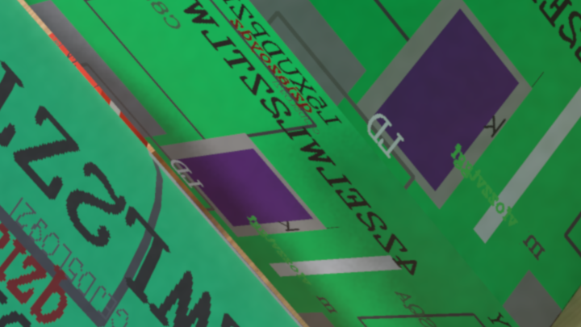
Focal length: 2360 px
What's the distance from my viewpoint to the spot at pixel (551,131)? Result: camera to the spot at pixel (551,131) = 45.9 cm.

45.9 cm

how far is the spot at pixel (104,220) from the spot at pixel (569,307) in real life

21.7 cm

